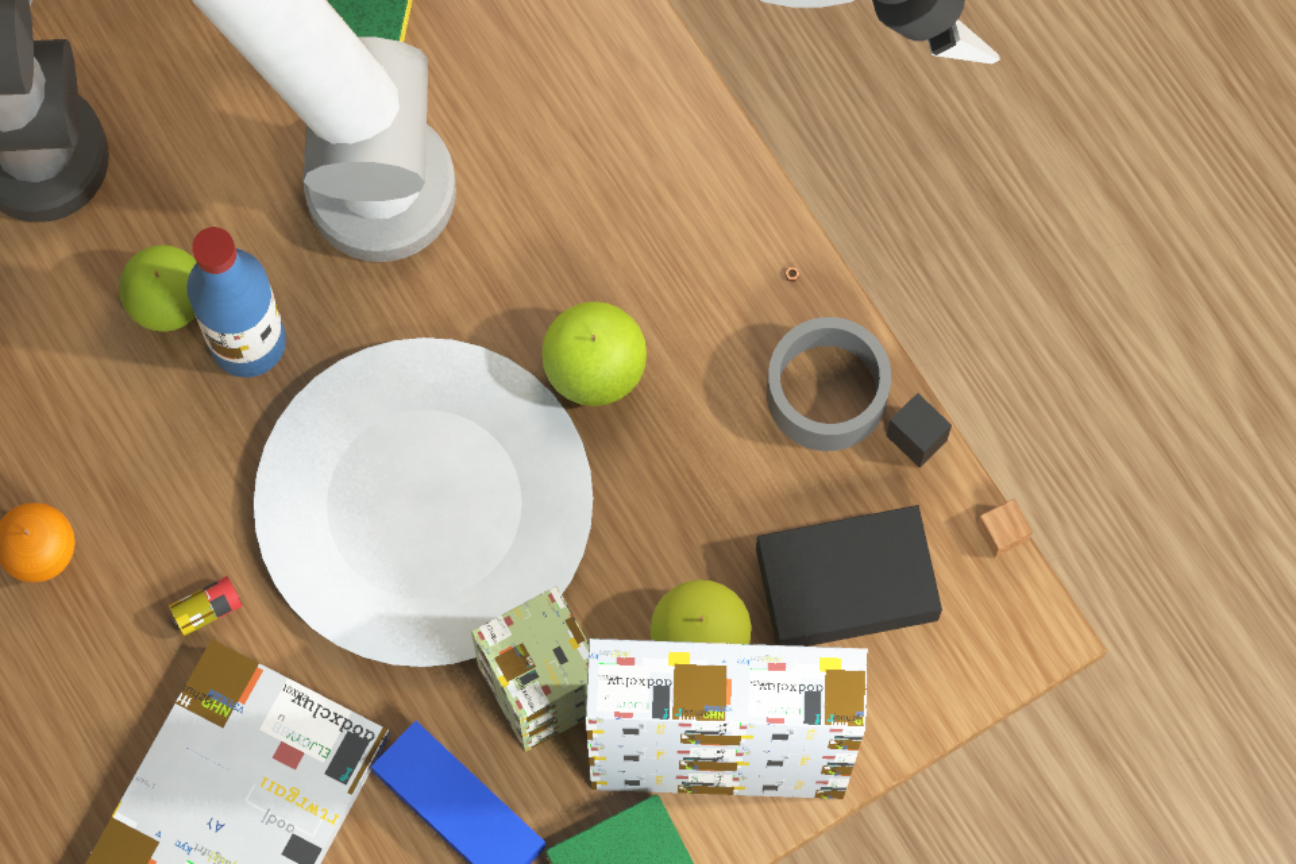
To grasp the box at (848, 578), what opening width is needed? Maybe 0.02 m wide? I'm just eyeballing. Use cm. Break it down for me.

Depth: about 273.3 cm
Opposite edges: (837, 520), (859, 635)
Span in pixels = sqrt((859 - 837)^2 + (635 - 520)^2) = 117 px
Focal length: about 3640 px
True span = depth * span in pixels / focal length = 273.3 * 117 / 3640 = 8.8 cm
